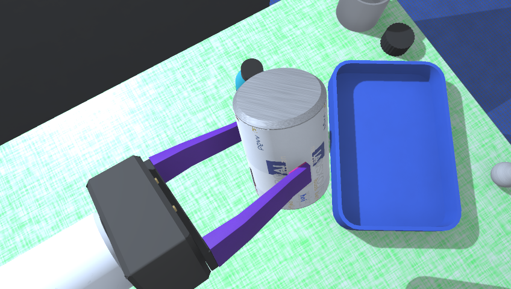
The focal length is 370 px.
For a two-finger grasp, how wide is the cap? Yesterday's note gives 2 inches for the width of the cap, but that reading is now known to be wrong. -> Roughly 1.9 inches
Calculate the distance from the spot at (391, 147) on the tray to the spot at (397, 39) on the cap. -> Roughly 7.3 inches
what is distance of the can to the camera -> Roughly 10.4 inches
